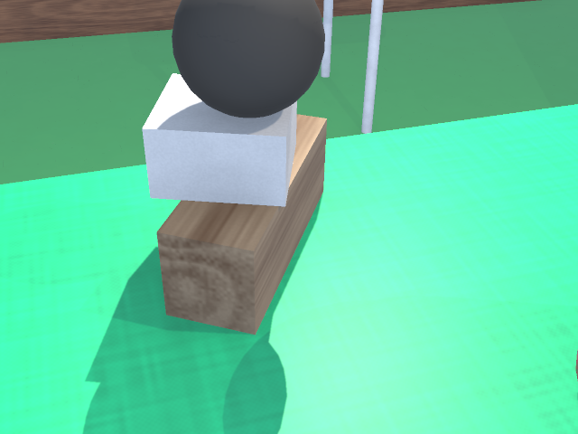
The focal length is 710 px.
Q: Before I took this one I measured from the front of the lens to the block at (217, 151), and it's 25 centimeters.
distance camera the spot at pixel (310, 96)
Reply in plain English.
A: The depth is 259.6 centimeters.
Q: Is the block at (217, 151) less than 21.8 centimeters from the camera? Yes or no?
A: No.
